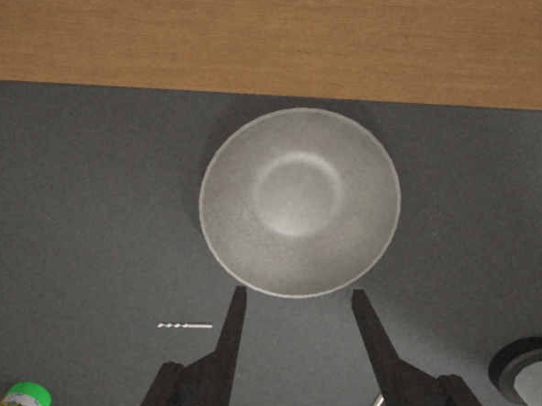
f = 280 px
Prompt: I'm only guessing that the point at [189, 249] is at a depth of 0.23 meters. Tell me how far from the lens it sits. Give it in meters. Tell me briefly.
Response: About 0.31 meters from the camera.

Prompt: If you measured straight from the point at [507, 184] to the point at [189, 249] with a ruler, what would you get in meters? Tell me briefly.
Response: Close to 0.33 meters.

